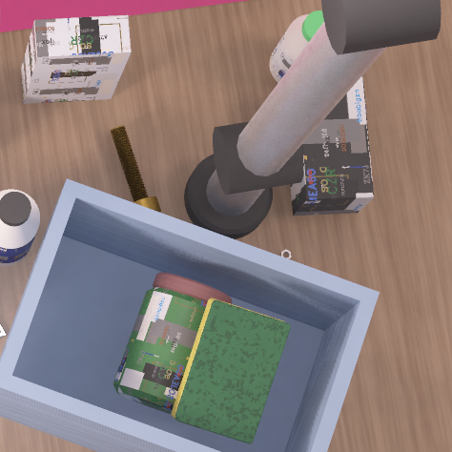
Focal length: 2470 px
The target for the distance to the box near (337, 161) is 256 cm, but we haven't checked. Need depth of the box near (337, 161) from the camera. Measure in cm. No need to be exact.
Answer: The camera is 235 cm from the box near (337, 161).
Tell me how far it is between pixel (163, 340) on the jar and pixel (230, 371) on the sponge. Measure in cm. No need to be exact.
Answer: roughly 7 cm
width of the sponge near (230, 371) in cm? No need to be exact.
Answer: 8 cm or so.
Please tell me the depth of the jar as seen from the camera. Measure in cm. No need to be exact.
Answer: The jar sits about 224 cm away.
